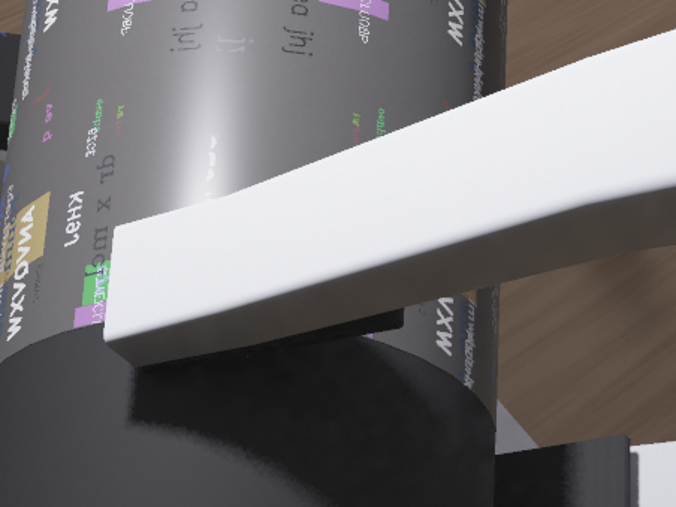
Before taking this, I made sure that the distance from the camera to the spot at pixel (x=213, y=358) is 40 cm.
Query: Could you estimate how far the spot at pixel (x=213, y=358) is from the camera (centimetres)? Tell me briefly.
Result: 40 cm from the camera.
